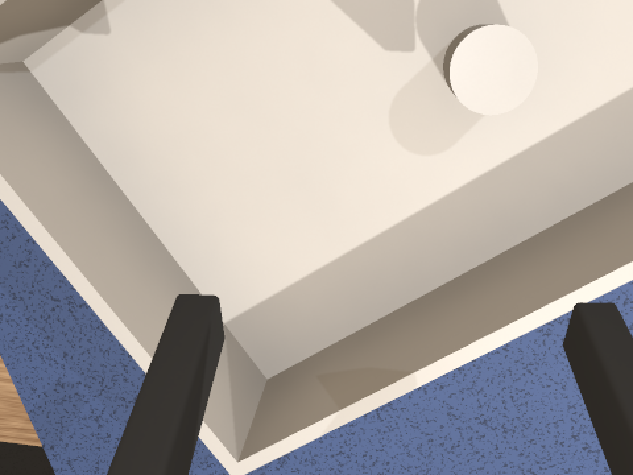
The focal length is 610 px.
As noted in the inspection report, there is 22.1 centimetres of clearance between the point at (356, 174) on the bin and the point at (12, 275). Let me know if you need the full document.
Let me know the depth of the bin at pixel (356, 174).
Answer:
33.3 centimetres.
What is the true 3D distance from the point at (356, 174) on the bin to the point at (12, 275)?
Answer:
22.1 centimetres.
